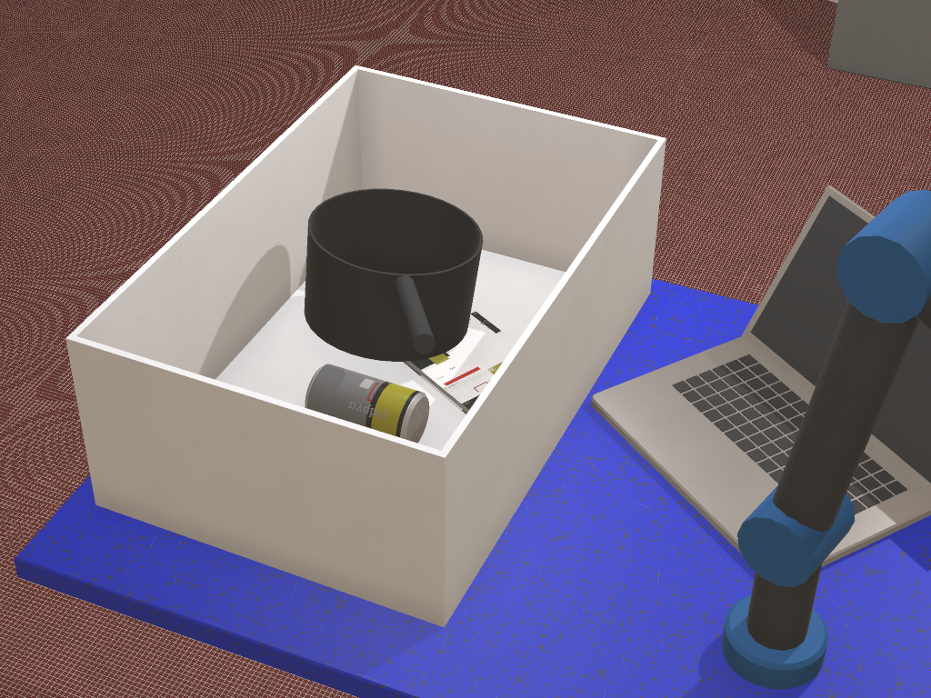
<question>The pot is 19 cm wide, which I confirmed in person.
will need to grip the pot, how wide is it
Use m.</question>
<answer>0.19</answer>
